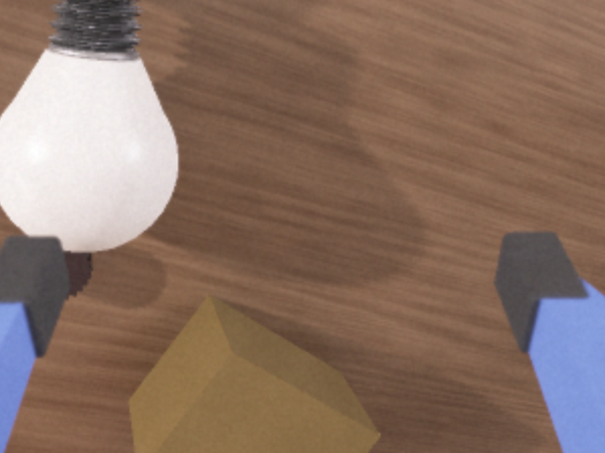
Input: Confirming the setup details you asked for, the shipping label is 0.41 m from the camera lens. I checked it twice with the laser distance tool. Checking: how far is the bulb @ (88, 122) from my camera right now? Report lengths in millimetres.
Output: 189
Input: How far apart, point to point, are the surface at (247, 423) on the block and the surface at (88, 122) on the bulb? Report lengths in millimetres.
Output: 113
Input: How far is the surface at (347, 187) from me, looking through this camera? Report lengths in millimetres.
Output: 271
